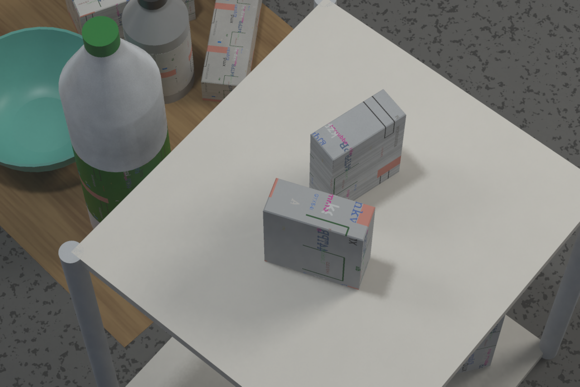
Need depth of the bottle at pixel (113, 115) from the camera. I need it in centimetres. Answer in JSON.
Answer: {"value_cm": 131.2}
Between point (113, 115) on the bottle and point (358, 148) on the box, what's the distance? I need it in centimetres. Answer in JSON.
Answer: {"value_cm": 28}
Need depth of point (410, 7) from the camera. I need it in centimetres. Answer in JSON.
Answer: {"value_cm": 166}
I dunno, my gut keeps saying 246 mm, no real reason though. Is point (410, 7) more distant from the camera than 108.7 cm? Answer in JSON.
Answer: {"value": true}
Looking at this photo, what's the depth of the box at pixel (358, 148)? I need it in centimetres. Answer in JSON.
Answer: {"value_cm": 111.7}
